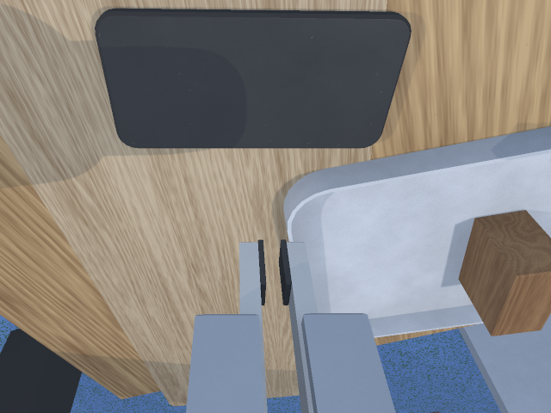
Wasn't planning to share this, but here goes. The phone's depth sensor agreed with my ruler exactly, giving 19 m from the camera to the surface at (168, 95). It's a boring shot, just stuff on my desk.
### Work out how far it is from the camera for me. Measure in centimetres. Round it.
That 19 m doesn't fit this picture. I'd estimate 19 centimeters.

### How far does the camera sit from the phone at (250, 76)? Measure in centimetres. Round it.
Maybe 19 centimeters.

